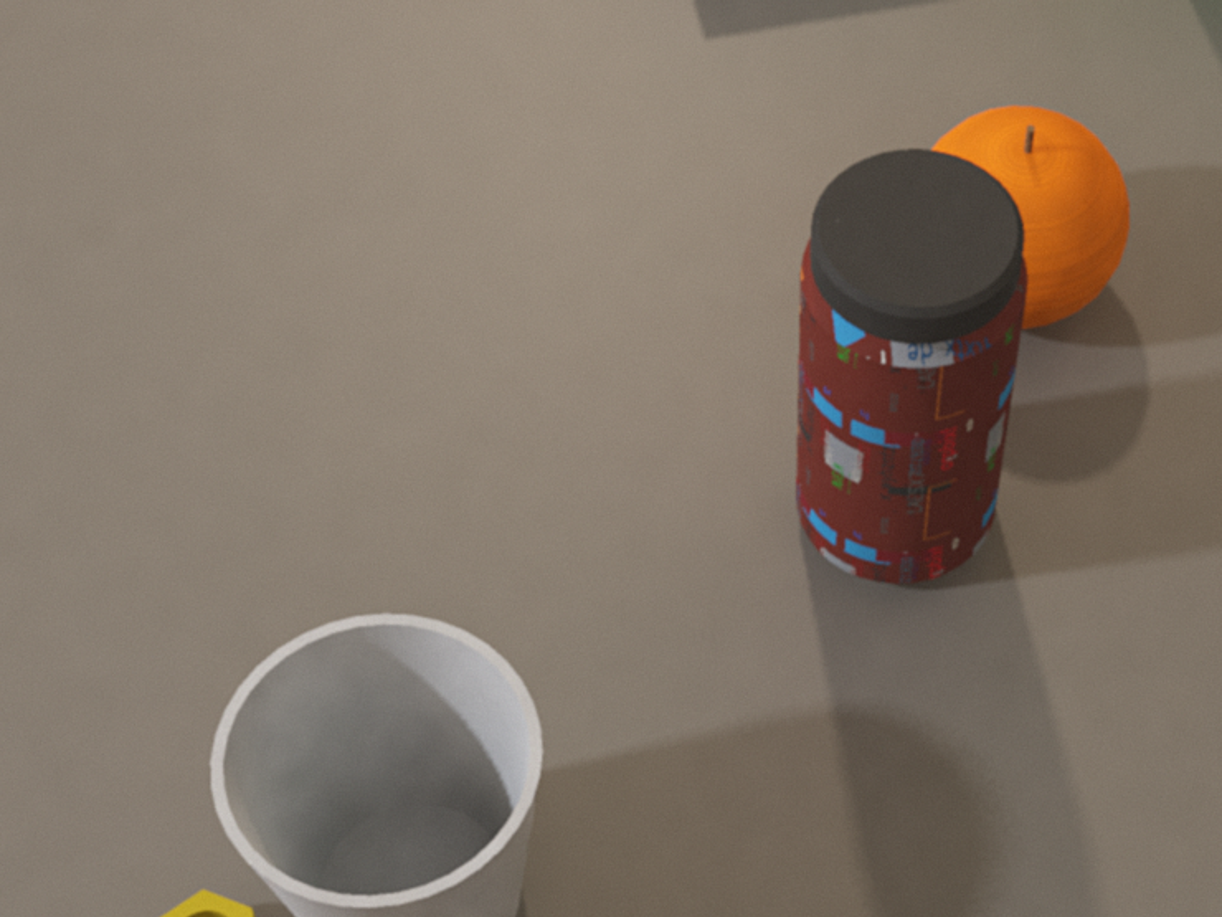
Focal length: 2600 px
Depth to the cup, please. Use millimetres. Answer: 719 mm
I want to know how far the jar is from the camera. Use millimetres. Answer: 670 mm
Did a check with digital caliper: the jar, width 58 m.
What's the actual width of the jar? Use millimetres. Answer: 58 m can't be right. It looks like about 58 mm.
